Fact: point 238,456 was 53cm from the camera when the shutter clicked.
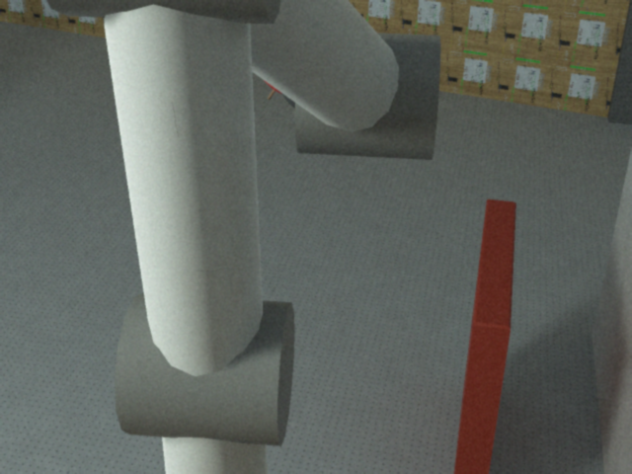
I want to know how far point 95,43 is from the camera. approx. 444.2cm
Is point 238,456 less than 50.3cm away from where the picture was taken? no
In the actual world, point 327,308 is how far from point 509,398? approx. 57.3cm
